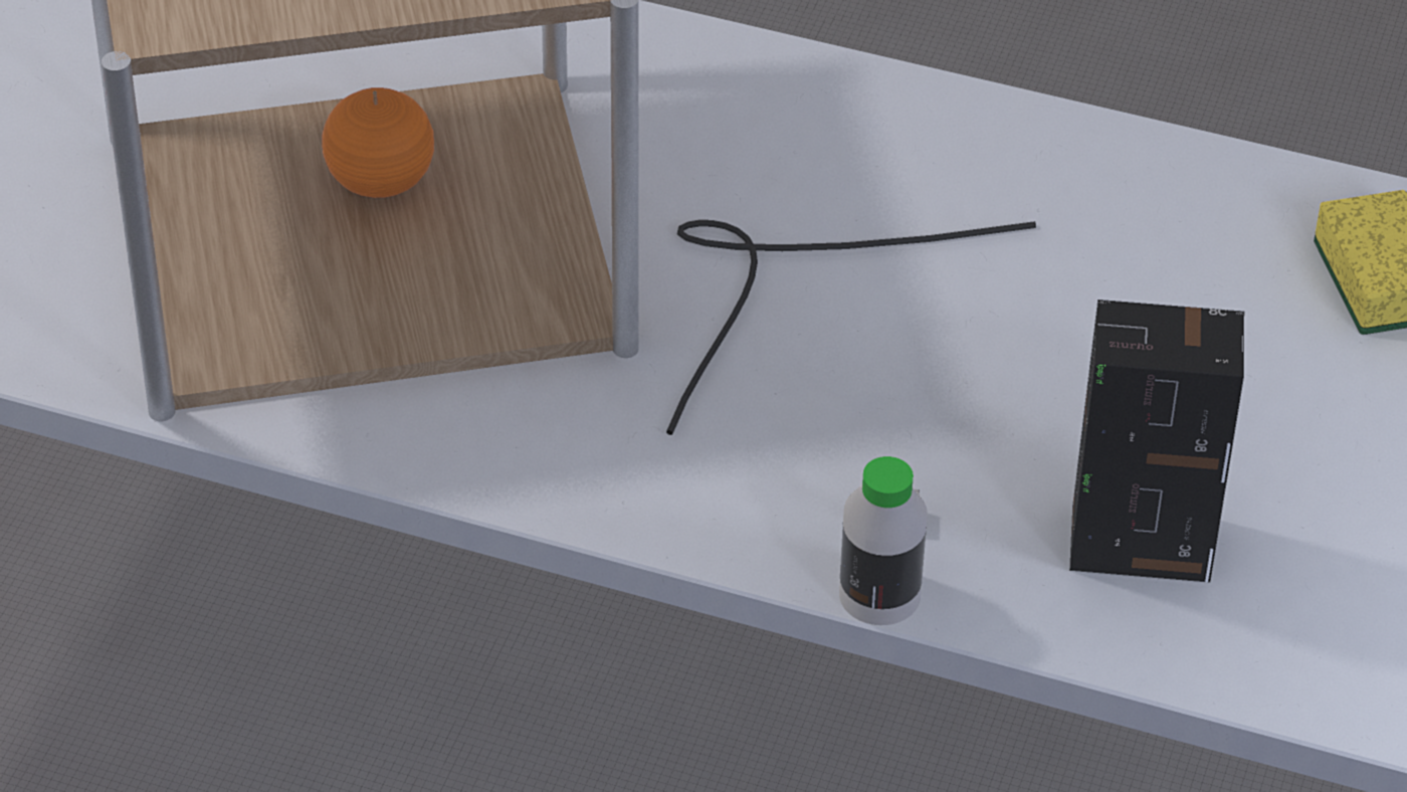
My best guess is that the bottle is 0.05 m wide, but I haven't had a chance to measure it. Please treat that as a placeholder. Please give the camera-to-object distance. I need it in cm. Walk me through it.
Real span ≈ 4.9 cm
Edges: (842, 538), (925, 543)
Apparent span = √((925 - 842)² + (543 - 538)²) = 83 px
Focal length ≈ 3770 px
Depth = focal length · real span / apparent span = 3770 · 4.9 / 83 = 222.6 cm
